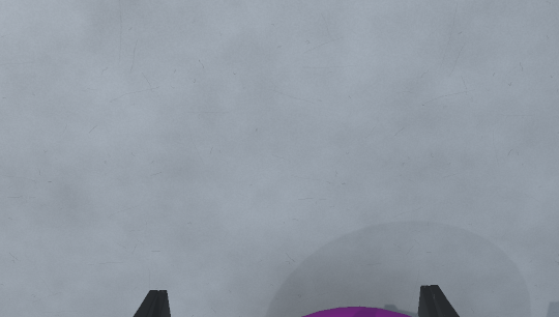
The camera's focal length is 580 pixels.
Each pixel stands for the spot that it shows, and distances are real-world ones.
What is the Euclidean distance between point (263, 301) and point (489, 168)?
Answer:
around 15 cm
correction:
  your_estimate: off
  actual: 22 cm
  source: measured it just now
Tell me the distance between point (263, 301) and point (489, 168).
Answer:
22 cm
